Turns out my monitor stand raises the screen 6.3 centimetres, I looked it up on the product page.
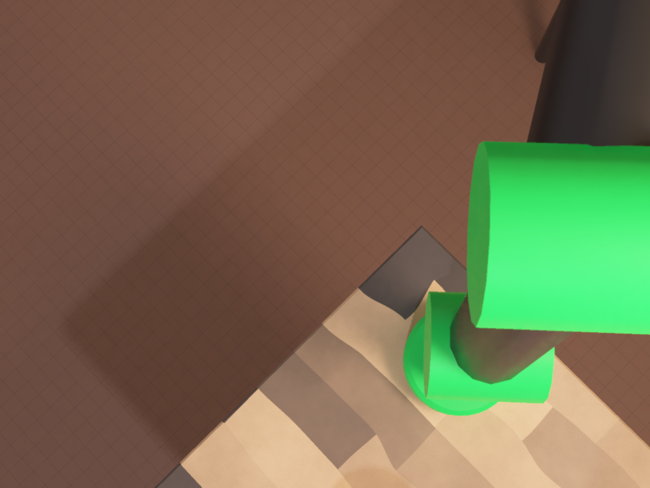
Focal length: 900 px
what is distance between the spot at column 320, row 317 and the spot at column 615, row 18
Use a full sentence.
The spot at column 320, row 317 and the spot at column 615, row 18 are 113.5 centimetres apart.

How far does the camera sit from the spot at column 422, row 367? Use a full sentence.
The distance between the lens and the spot at column 422, row 367 is 72.7 centimetres.

